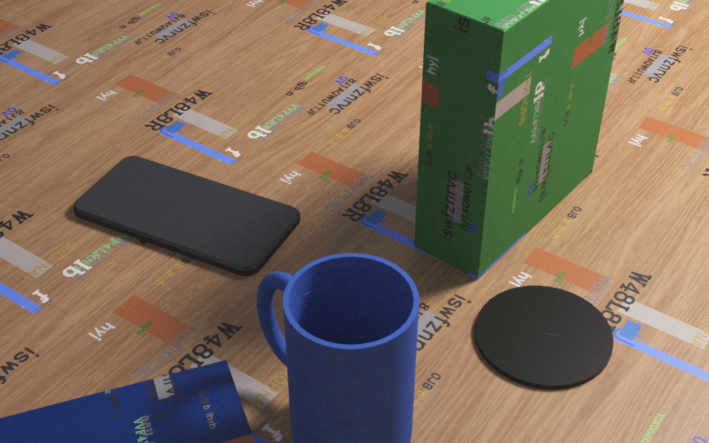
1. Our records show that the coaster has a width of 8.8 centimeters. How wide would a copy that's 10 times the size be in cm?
That would be 88 centimeters.
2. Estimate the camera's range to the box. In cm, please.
In camera coordinates, the box has a depth of 63.9 centimeters.
